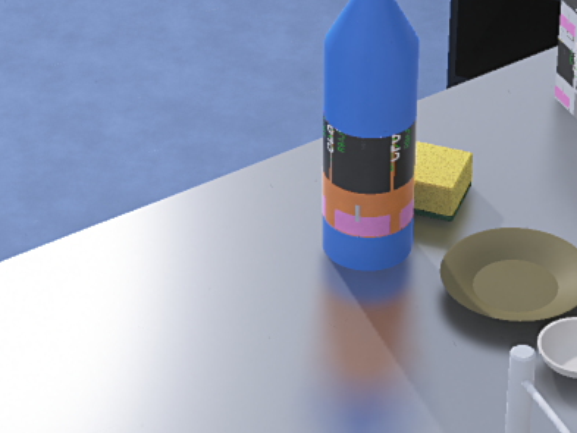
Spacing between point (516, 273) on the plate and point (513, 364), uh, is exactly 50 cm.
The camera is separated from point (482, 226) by 260 cm.
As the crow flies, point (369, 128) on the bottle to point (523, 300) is 23 cm.
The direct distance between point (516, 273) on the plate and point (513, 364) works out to 50 cm.
